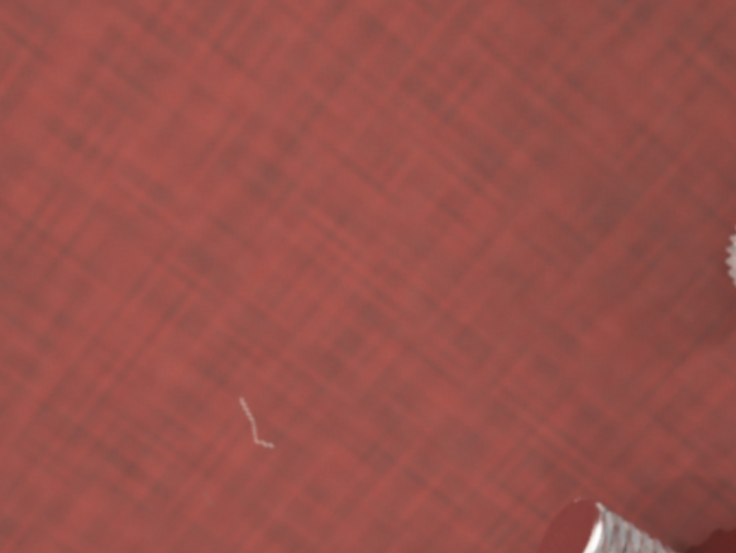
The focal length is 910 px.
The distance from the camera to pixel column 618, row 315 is 0.185 m.
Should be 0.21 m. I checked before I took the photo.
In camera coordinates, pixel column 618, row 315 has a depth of 0.21 m.
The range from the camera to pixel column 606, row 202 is 0.203 m.
